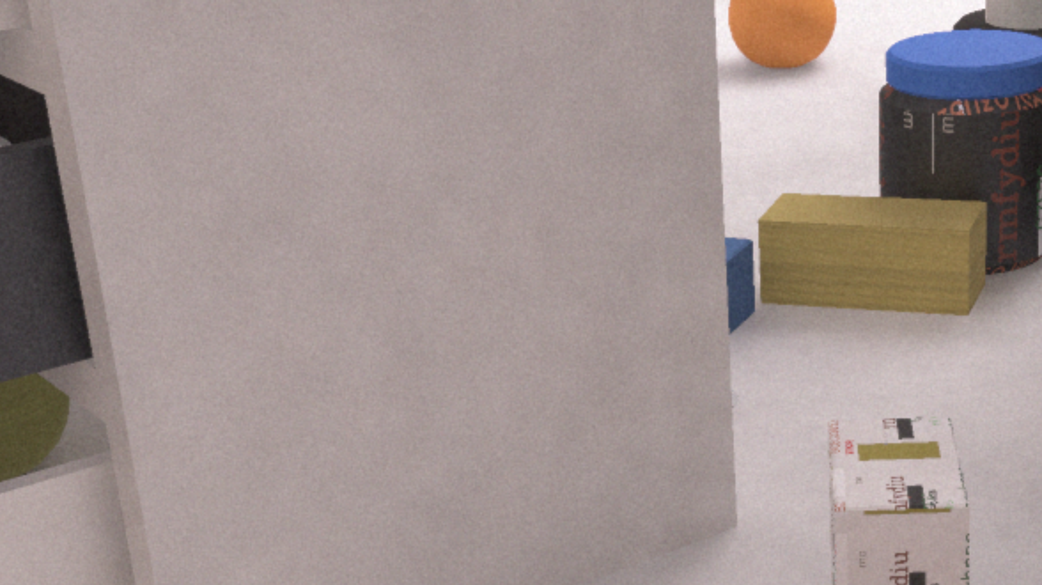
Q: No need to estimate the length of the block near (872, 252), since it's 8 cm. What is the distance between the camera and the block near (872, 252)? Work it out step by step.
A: Real size = 8.0 cm (as stated)
Edges: (759, 249), (984, 259)
Apparent size = sqrt((984 - 759)^2 + (259 - 249)^2) = 225 px
Focal length: about 2080 px
Distance = focal length * real size / apparent size = 2080 * 8.0 / 225 = 74.0 cm
